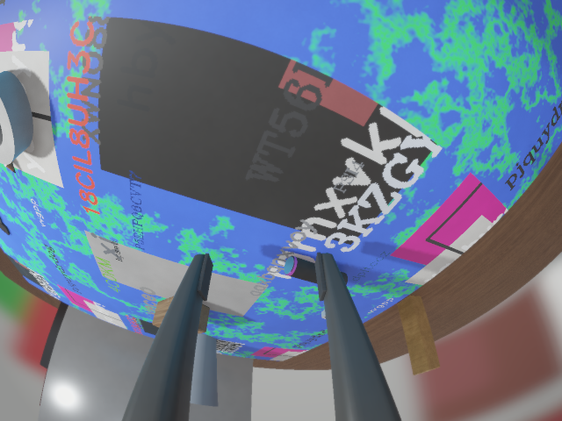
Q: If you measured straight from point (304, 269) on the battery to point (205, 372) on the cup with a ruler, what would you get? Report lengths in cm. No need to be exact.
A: ~25 cm
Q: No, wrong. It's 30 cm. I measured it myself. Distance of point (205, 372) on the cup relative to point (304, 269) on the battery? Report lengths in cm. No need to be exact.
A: 30 cm
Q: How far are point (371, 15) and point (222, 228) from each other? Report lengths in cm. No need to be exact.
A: ~17 cm
